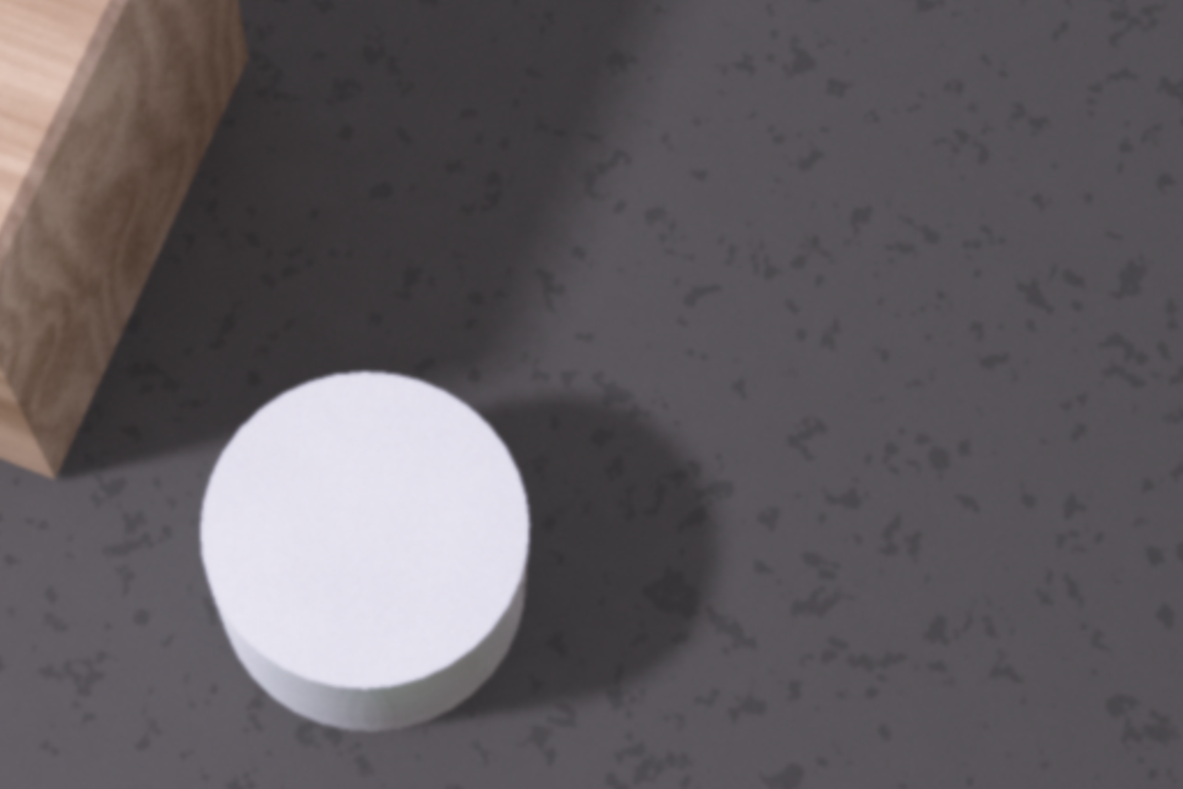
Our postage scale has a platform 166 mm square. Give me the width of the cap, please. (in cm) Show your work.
Distance ≈ 32.1 cm
Edges: (204, 551), (526, 551)
Span in the image = 526 - 204 = 322 px
Focal length ≈ 2860 px
Actual span = distance * span in the image / focal length = 32.1 * 322 / 2860 = 3.6 cm
